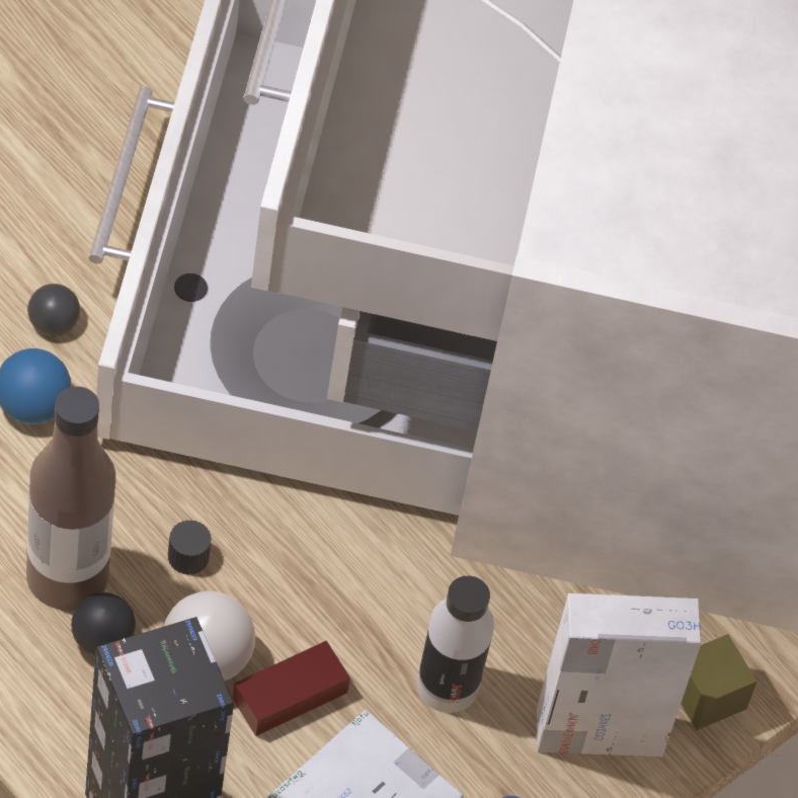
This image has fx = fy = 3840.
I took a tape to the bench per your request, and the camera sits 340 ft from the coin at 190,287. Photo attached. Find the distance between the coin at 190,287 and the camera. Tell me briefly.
About 9.6 ft, going by the photo. Is 340 ft a typo?

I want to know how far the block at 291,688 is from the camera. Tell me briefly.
Roughly 9.1 ft from the viewpoint.

